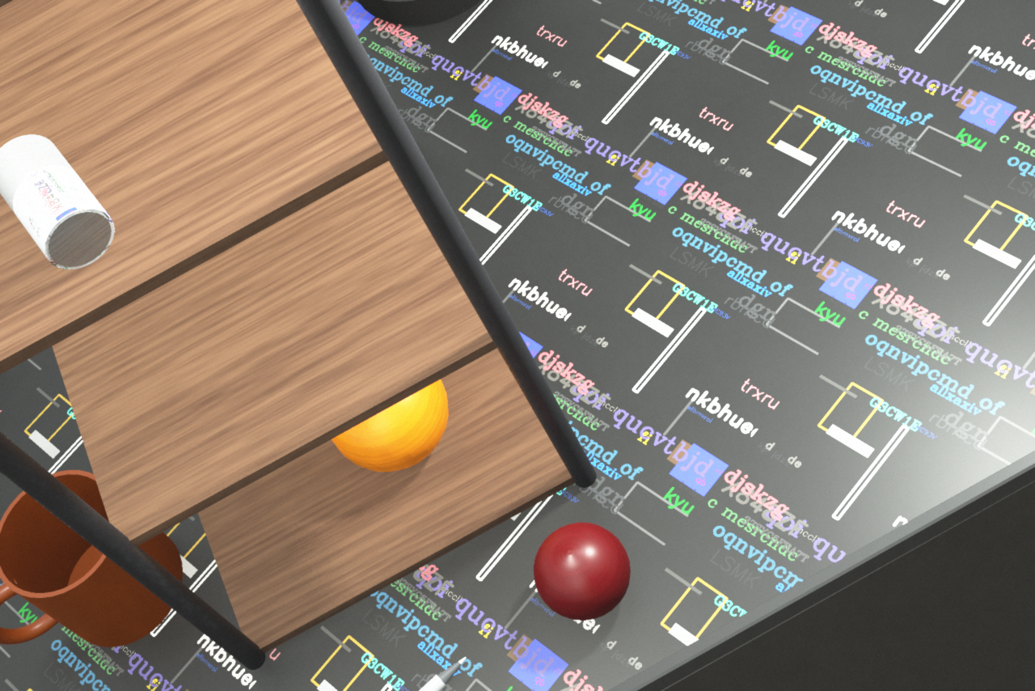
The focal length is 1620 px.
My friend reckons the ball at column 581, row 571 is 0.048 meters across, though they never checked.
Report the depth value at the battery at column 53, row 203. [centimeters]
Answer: 71.4 cm
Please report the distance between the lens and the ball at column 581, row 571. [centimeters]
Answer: 92.1 cm
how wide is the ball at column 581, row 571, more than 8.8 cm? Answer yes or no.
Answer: no
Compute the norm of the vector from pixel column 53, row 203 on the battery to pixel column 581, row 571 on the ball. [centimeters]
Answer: 37 cm
